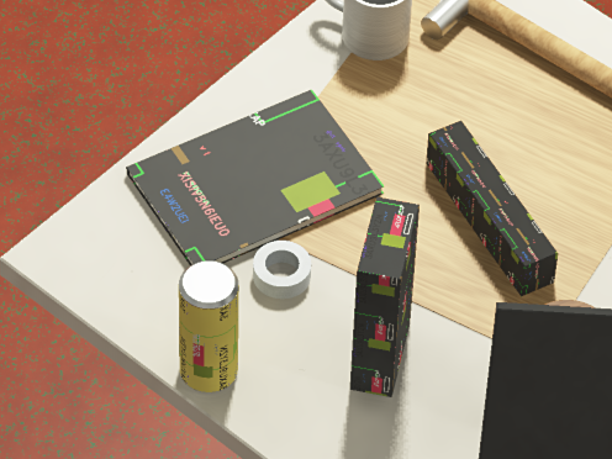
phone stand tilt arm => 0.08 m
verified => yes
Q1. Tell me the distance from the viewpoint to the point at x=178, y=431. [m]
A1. 3.86 m

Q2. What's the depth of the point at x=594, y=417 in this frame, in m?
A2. 2.66 m

